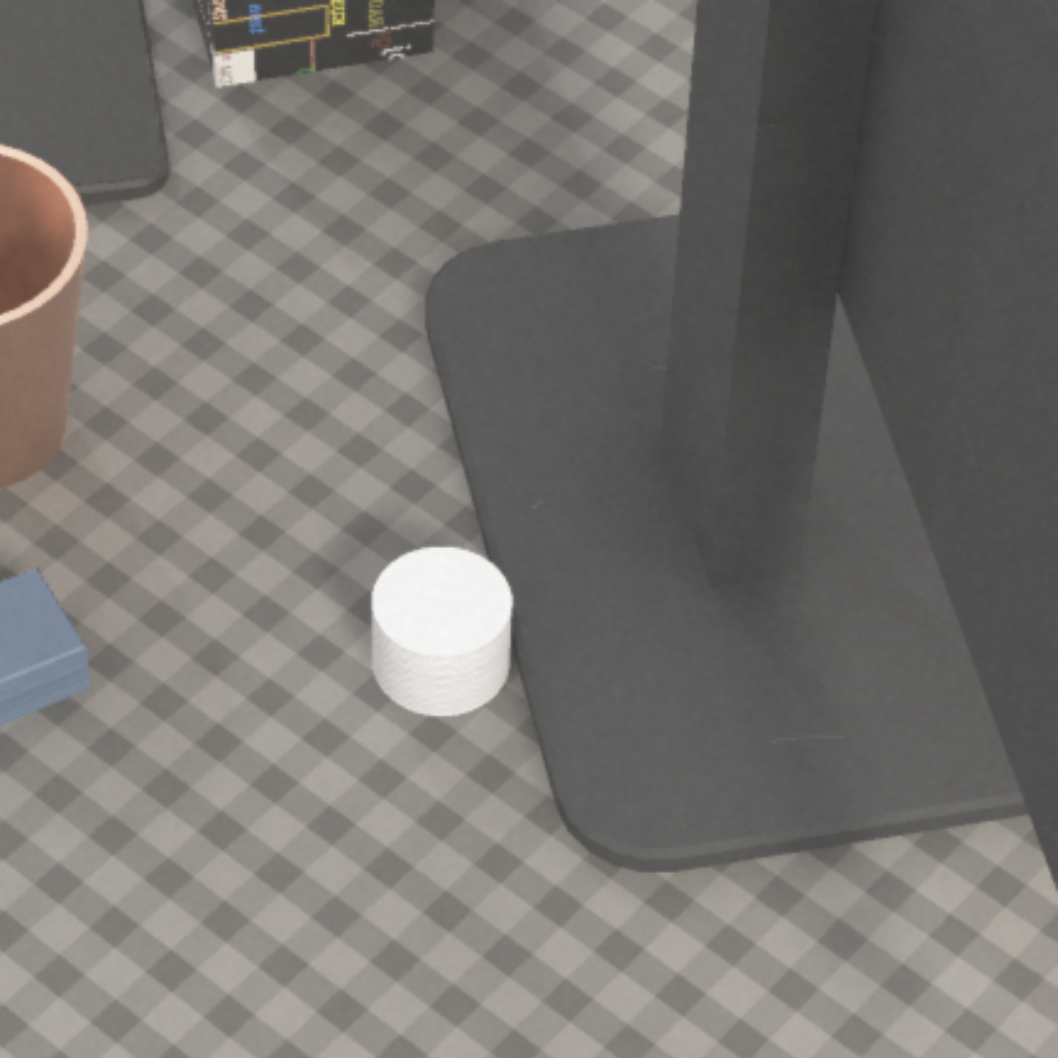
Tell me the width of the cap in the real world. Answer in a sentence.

The cap measures 3.6 centimetres across.

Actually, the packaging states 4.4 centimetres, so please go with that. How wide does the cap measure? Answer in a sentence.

Edge to edge, the cap spans 4.4 centimetres.

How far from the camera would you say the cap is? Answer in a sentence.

The camera is separated from the cap by 126.5 centimetres.

